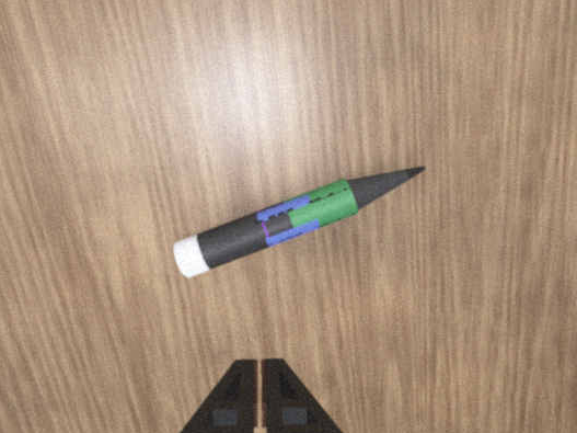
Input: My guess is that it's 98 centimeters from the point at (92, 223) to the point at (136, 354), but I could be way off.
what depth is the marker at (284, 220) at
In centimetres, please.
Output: About 20 cm.
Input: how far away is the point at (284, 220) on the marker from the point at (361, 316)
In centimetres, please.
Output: About 7.2 cm.
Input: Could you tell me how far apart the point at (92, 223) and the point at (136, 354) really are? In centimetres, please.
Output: About 7.1 cm.
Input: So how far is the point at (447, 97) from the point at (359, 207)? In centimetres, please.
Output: About 6.2 cm.
